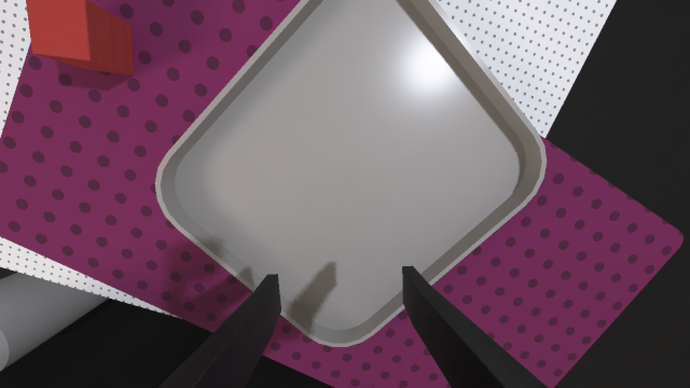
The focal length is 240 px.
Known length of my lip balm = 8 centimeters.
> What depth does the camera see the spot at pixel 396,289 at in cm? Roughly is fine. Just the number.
26
